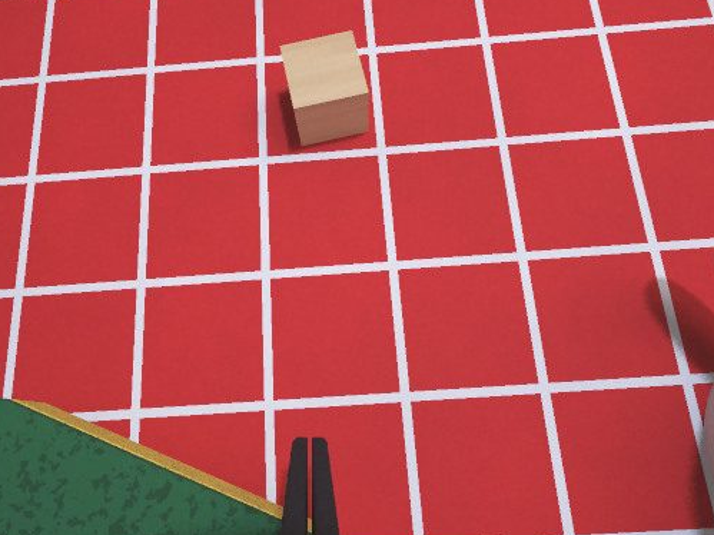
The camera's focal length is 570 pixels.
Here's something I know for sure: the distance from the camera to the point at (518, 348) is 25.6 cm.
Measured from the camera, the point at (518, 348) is 25.6 cm away.
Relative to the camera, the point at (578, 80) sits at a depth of 29.4 cm.
